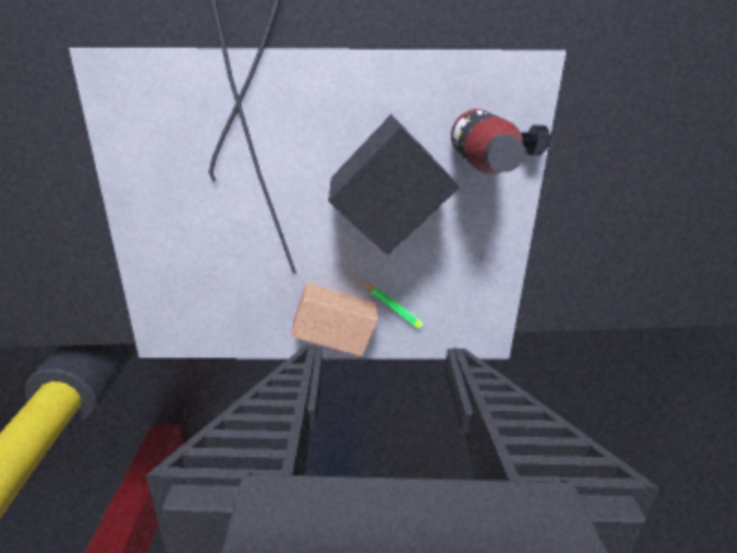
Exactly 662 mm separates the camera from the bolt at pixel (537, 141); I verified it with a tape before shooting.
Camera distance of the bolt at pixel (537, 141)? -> No need to estimate: it's 662 mm.
